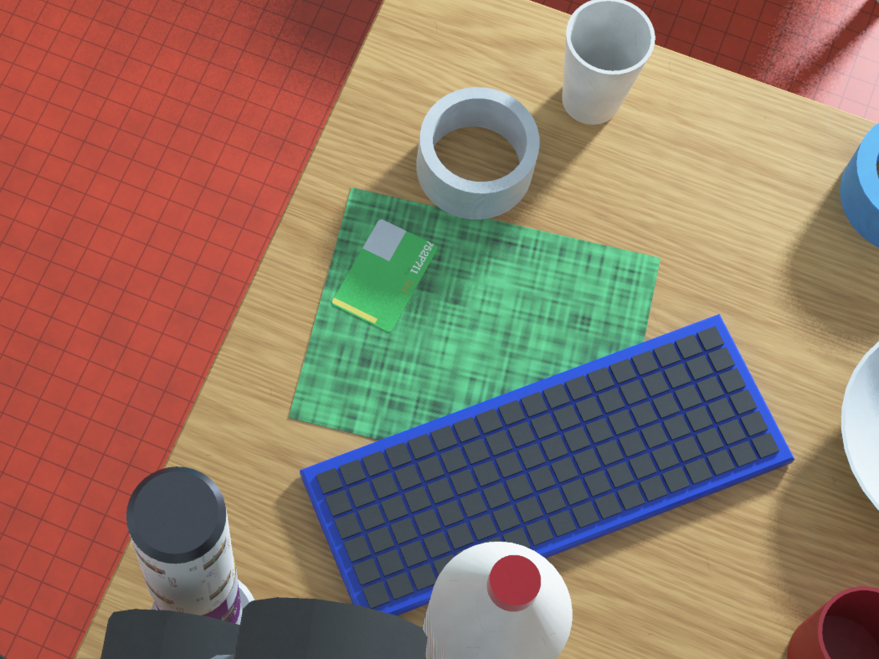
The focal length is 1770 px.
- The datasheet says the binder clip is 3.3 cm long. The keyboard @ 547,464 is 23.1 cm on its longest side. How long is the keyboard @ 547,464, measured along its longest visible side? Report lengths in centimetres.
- 23.1 cm, going by the figure you gave.
